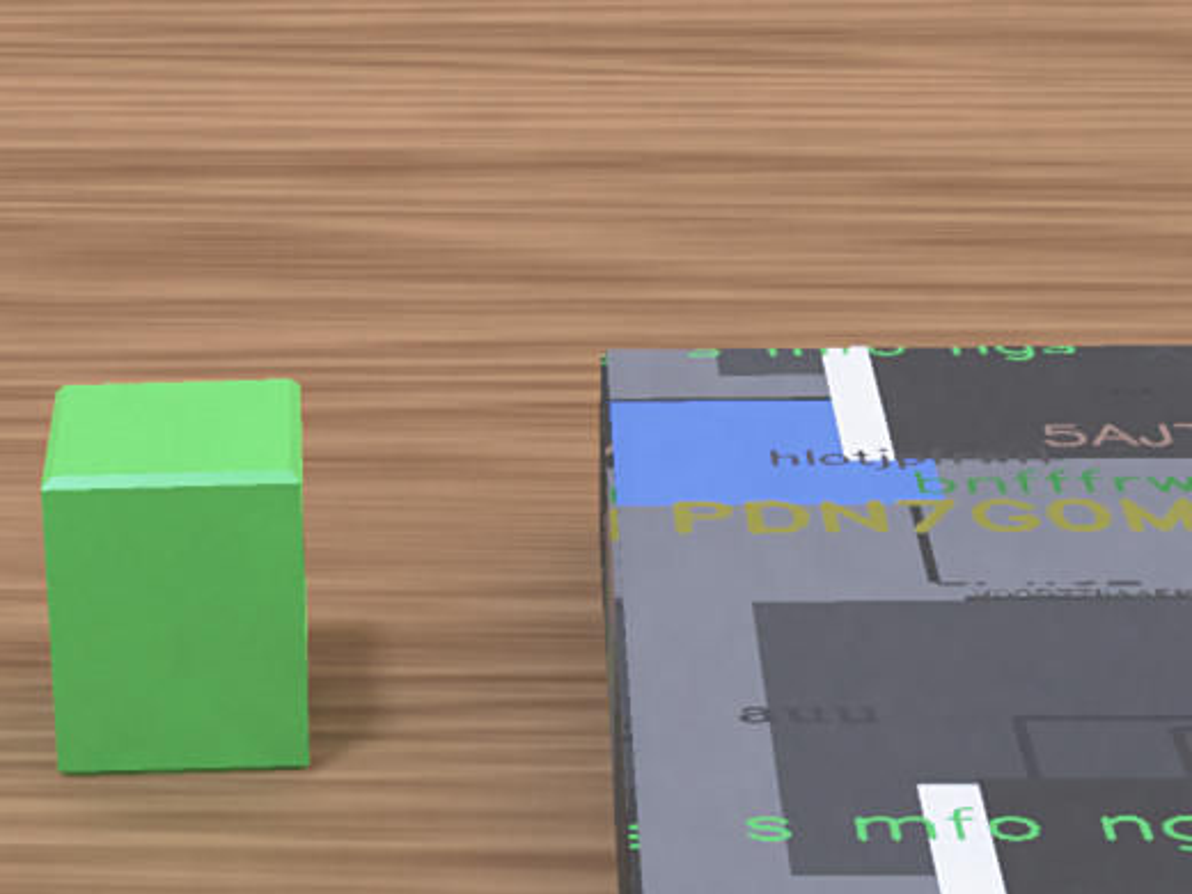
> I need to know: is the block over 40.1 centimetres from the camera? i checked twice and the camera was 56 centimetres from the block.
Yes
